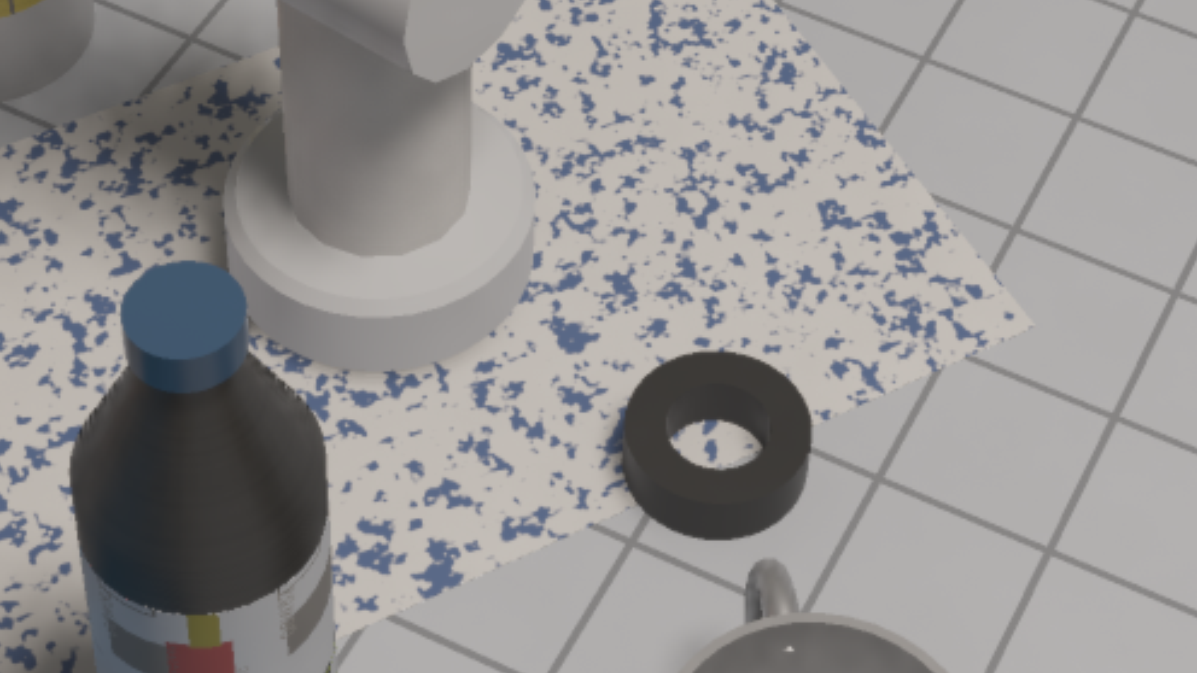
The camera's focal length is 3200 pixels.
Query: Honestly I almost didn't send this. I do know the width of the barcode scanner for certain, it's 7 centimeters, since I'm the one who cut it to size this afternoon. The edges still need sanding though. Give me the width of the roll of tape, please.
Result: 5.6 centimeters
